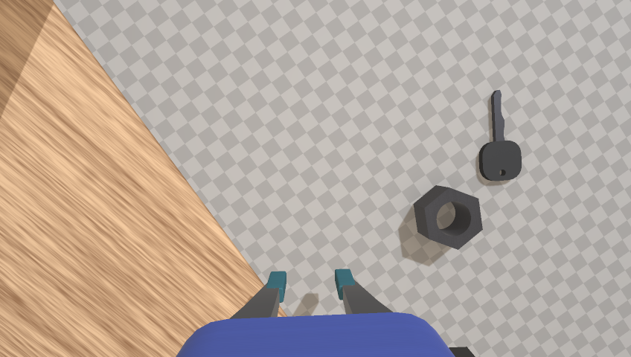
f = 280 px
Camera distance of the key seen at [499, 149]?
Its depth is about 174 millimetres.
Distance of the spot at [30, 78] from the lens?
It's roughly 167 millimetres from the lens.
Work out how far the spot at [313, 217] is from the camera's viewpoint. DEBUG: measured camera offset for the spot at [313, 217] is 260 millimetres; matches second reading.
The depth is 260 millimetres.
